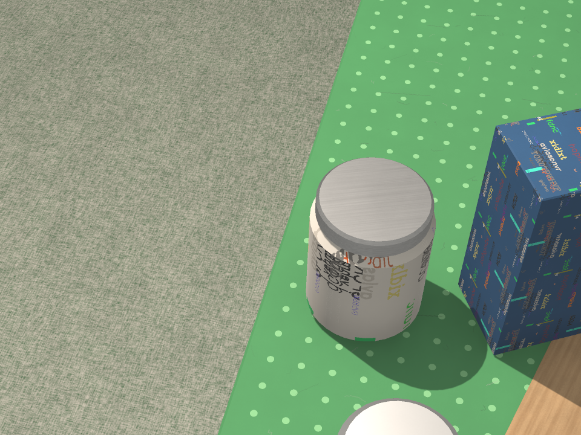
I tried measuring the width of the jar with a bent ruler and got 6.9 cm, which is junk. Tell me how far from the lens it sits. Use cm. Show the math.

True size: about 7.8 cm
Opposite edges: (308, 246), (430, 252)
Size in pixels = sqrt((430 - 308)^2 + (252 - 246)^2) = 122 px
Focal length: about 1020 px
Depth = focal length * true size / size in pixels = 1020 * 7.8 / 122 = 65.2 cm
